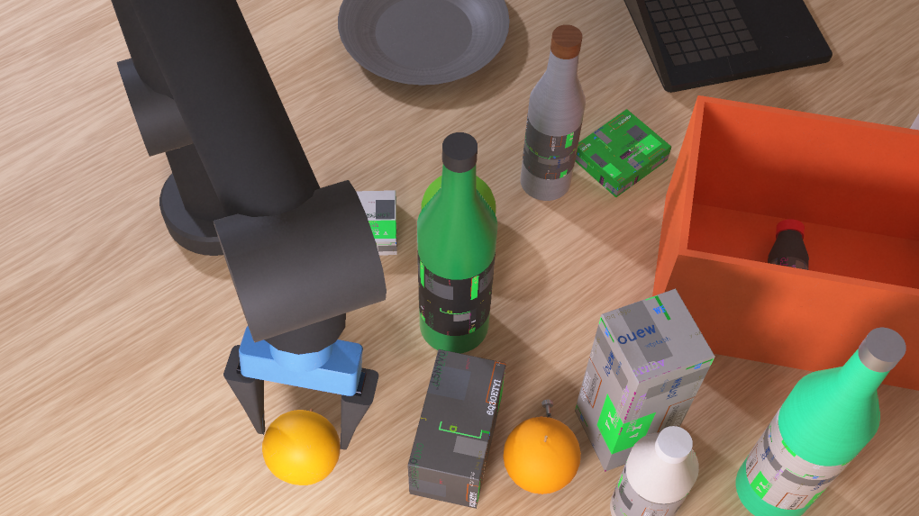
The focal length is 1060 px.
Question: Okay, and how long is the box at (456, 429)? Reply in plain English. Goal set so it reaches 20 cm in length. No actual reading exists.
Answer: Looks like 15 cm.

